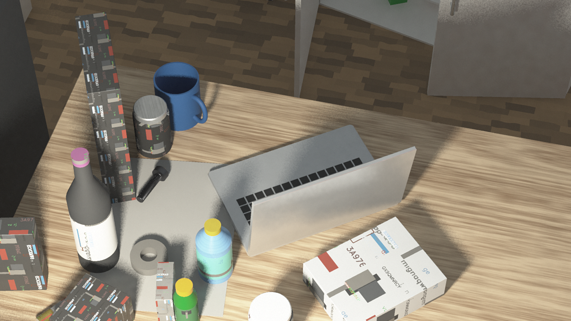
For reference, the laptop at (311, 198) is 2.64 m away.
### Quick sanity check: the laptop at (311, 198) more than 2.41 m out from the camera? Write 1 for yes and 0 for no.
1

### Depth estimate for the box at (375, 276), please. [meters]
approx. 2.65 m

